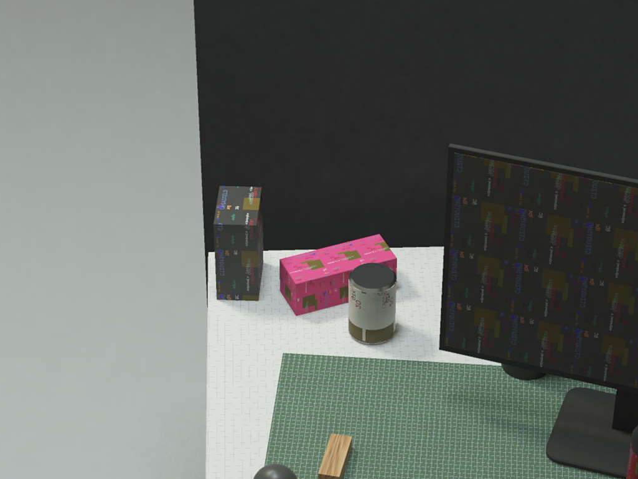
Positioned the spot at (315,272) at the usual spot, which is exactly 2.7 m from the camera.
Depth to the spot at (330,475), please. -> 2.43 m
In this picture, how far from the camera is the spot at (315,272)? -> 2.7 m
